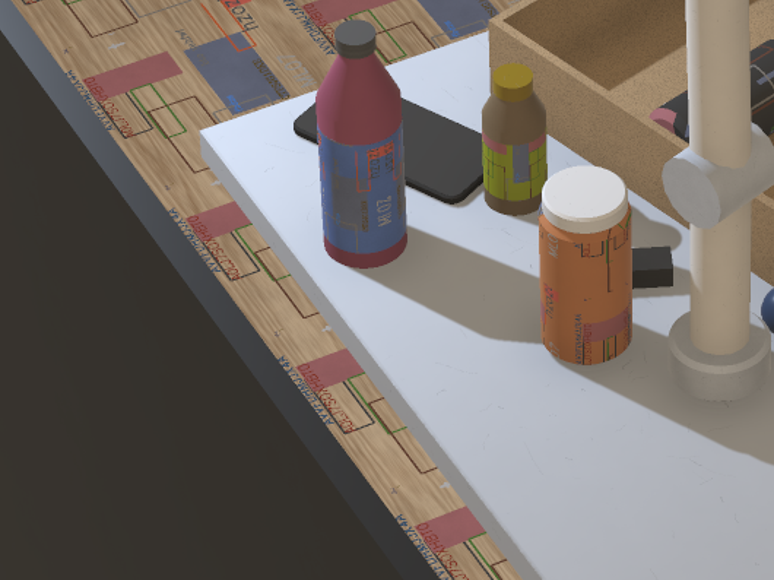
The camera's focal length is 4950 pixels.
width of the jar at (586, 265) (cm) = 7
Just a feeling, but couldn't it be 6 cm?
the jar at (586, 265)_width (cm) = 7
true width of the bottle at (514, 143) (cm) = 5
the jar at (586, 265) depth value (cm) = 355
